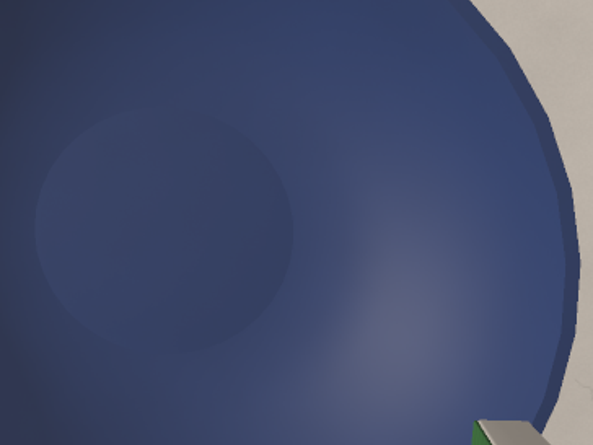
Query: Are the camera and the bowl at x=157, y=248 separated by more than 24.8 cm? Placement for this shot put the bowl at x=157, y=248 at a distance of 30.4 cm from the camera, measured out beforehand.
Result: Yes
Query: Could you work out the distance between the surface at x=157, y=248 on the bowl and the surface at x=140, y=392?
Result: 6.2 cm
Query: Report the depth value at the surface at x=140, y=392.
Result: 31.8 cm
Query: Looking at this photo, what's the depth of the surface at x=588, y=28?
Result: 30.1 cm
